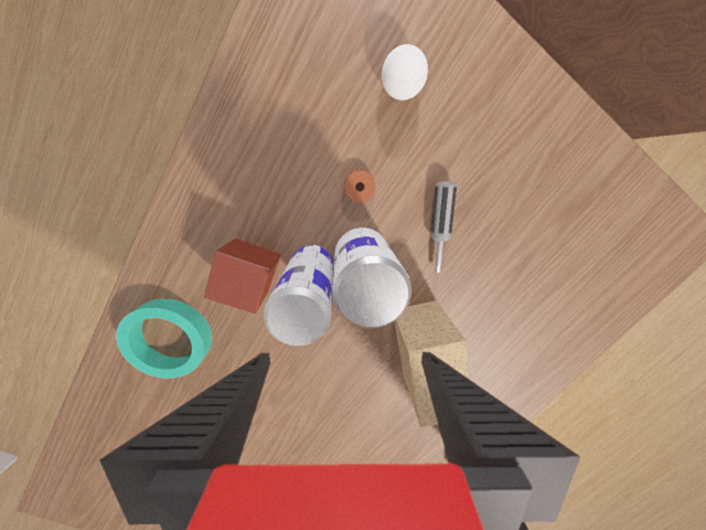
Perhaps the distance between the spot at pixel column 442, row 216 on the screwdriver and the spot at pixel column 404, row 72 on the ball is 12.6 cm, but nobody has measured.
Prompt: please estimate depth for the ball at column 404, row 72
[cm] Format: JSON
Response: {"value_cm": 24}

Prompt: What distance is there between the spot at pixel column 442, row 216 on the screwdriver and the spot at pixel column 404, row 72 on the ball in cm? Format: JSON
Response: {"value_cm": 14.4}

